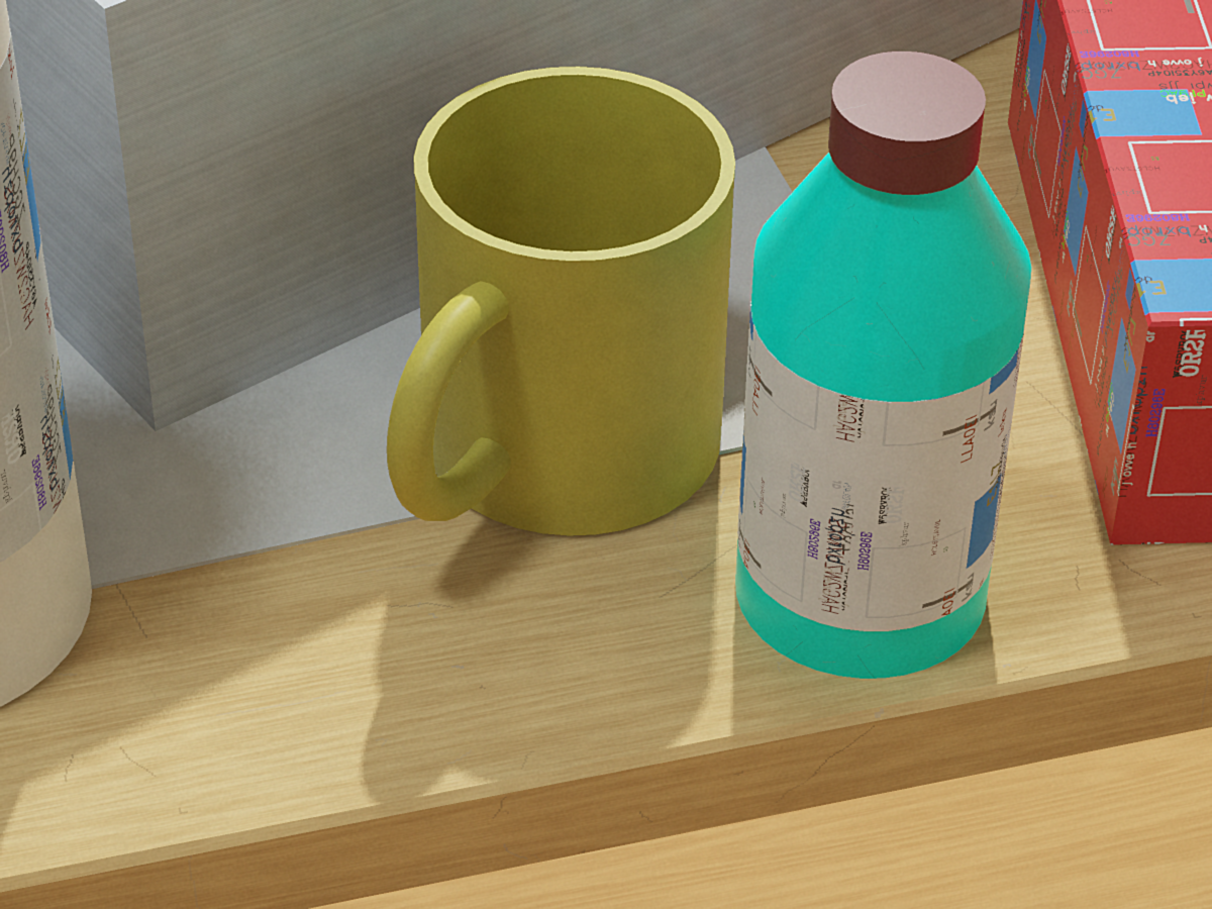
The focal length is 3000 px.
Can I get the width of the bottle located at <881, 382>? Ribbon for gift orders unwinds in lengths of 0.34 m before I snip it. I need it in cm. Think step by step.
Distance from the camera ≈ 62.0 cm
Edges: (749, 347), (1016, 382)
Apparent size = √((1016 - 749)² + (382 - 347)²) = 269 px
True size = distance from the camera × apparent size / focal length = 62.0 × 269 / 3000 = 5.6 cm
